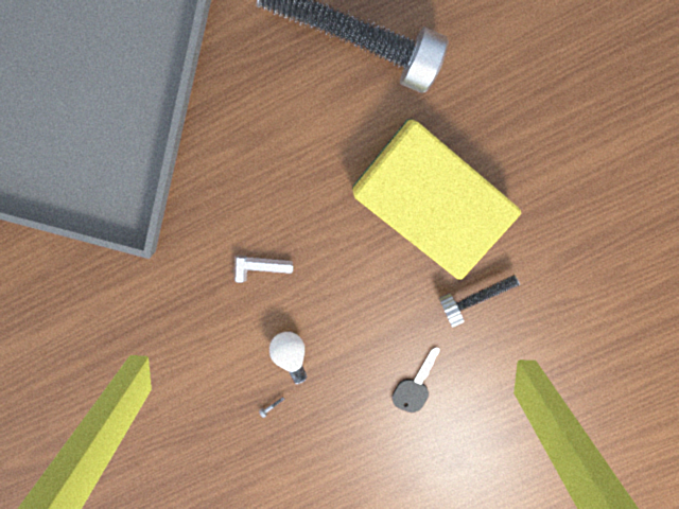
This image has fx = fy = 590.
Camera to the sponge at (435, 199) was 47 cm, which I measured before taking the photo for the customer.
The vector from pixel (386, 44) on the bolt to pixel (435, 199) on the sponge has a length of 12.4 cm.
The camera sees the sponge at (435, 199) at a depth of 47 cm.
